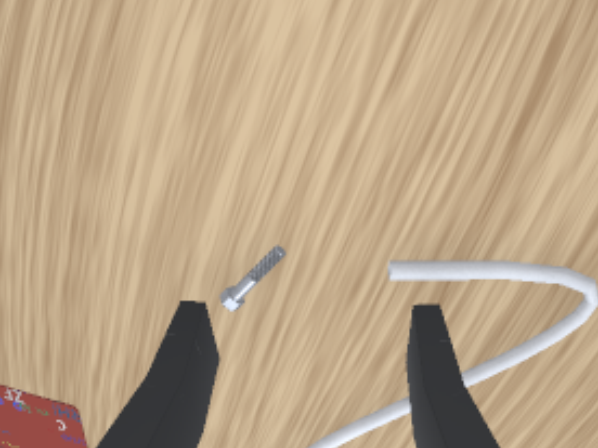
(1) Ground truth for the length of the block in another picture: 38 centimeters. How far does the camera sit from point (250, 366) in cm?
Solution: About 16.2 cm.
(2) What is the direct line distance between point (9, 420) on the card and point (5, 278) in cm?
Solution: About 7.9 cm.
